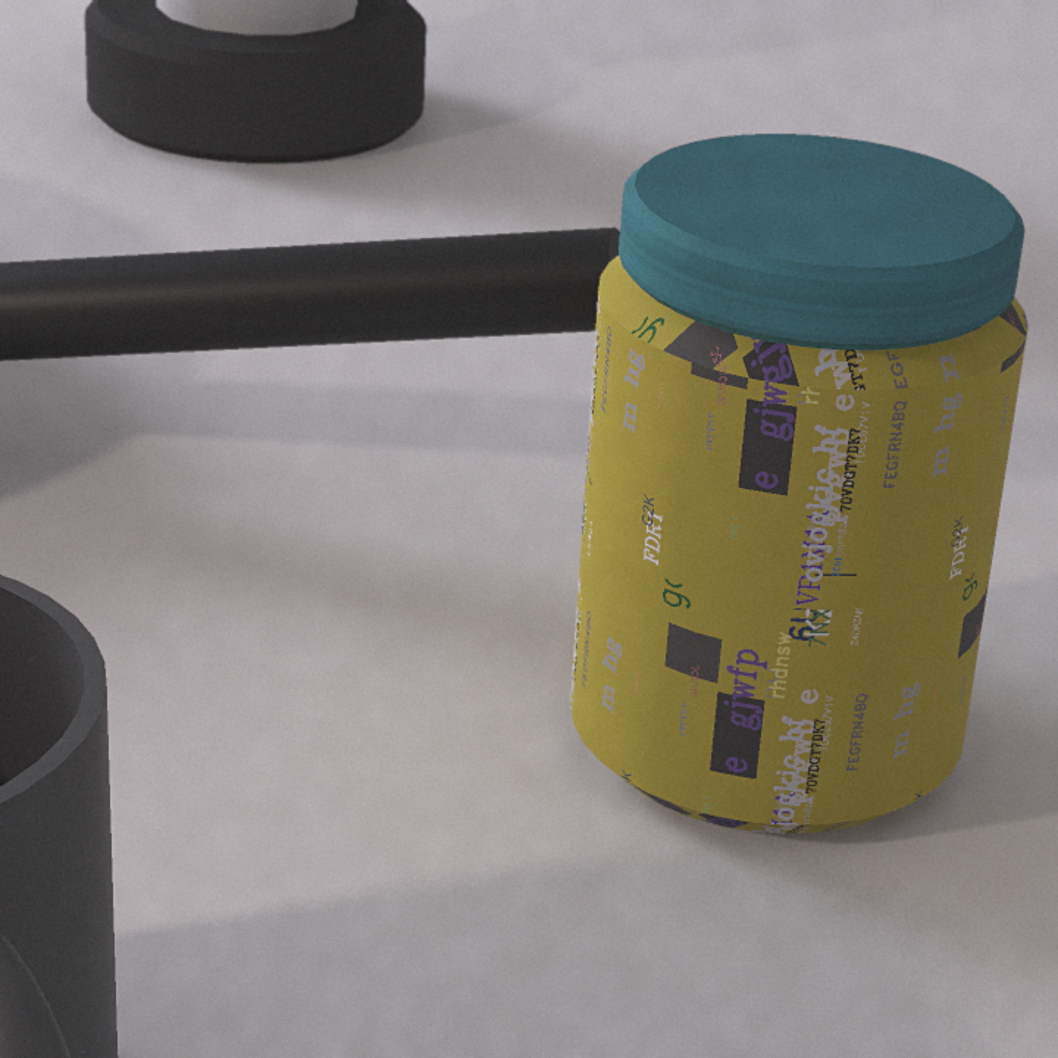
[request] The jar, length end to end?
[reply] 0.13 m
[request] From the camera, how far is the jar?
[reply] 0.43 m
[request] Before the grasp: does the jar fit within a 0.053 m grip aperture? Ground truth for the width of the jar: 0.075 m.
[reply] no
